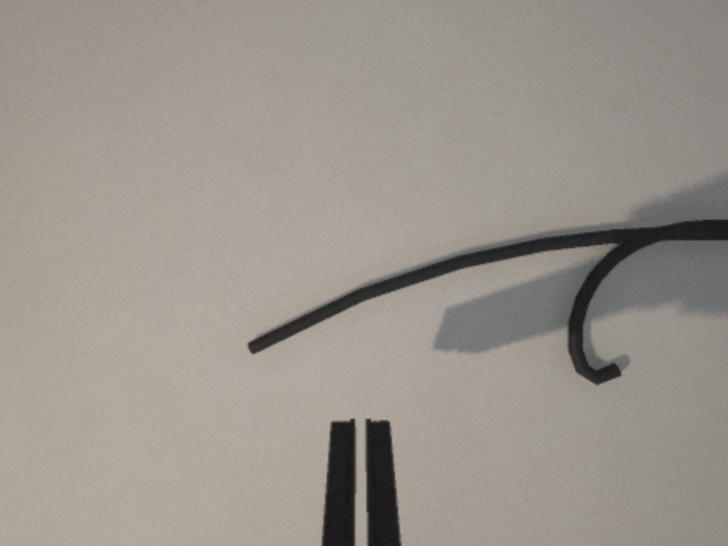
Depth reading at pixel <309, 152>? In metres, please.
0.165 m

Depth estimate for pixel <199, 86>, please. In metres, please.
0.17 m

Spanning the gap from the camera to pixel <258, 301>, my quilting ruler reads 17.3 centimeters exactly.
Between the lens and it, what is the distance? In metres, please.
0.173 m

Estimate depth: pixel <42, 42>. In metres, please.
0.186 m

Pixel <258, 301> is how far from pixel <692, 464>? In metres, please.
0.151 m

